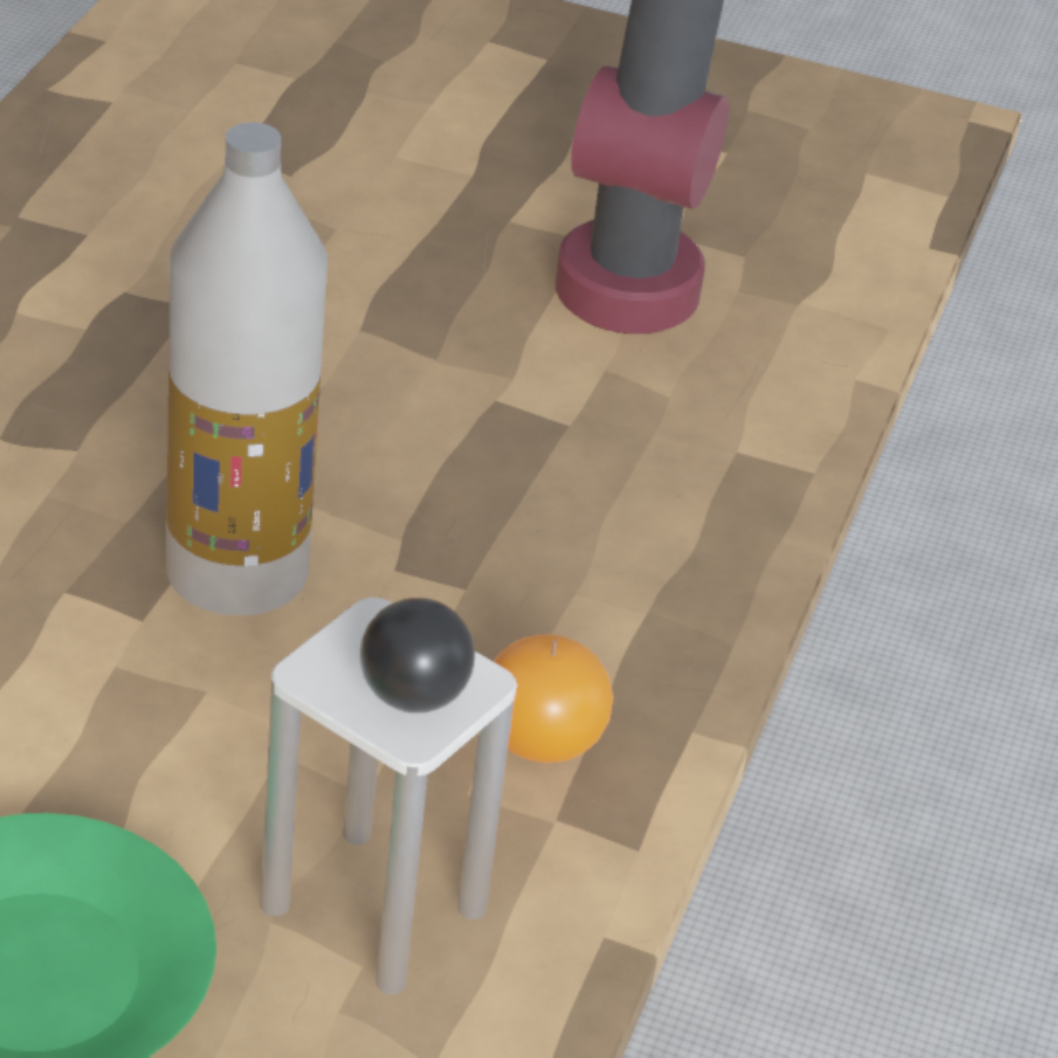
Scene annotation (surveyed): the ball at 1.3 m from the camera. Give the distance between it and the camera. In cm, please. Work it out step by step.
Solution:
Distance from the camera = 130.0 cm (given)
No estimate is needed, so the answer is 130.0 cm.
